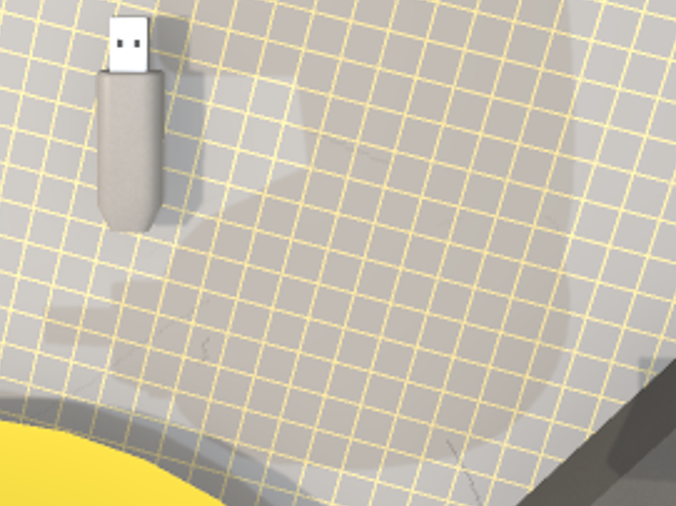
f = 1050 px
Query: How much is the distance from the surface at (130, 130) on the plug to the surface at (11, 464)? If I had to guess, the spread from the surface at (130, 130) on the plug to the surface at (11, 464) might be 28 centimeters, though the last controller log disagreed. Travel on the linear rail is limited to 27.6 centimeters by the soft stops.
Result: It's about 8.2 centimeters.
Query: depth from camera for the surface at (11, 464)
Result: That's 23.7 centimeters.
